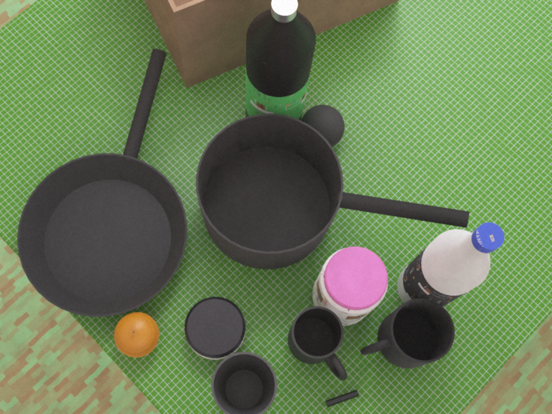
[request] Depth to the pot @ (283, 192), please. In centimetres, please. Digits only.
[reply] 109.7
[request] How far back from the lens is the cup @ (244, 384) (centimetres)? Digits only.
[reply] 101.3
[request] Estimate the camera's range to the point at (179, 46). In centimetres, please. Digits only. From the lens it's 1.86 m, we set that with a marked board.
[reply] 186
